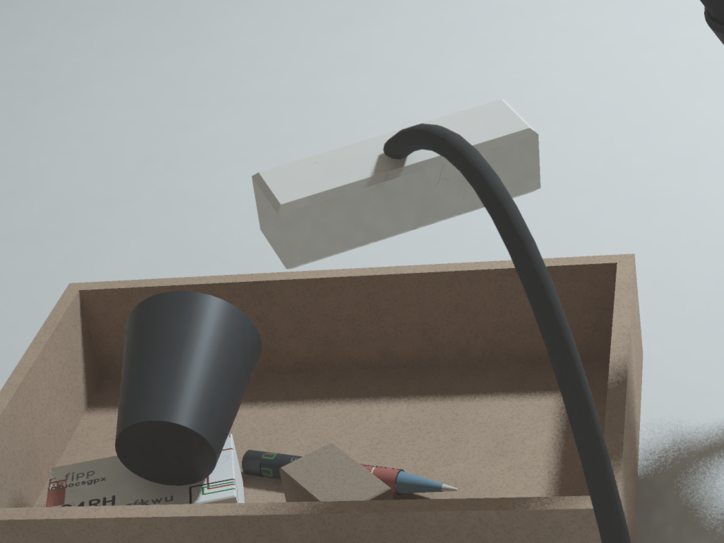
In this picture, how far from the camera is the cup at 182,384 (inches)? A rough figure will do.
37
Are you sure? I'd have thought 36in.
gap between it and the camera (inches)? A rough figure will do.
37
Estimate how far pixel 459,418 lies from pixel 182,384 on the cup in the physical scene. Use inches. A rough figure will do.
8
